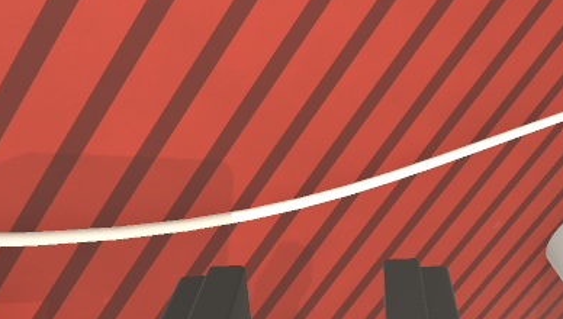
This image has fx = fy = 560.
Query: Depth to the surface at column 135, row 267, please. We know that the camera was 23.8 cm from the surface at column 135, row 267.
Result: 23.8 cm.
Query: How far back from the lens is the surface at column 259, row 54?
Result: 19.3 cm.
